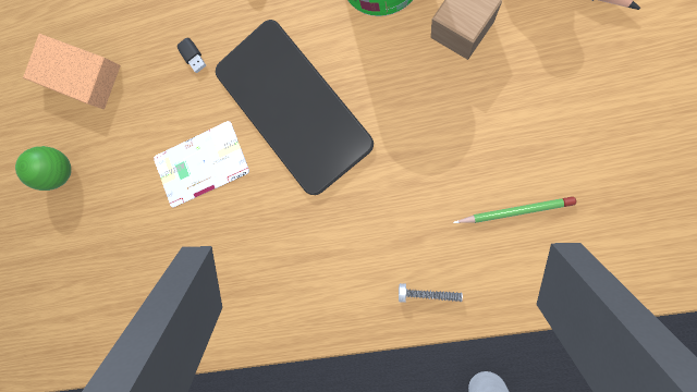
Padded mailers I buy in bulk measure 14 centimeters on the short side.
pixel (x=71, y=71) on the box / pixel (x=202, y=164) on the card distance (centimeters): 15.5
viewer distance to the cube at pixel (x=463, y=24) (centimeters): 30.3
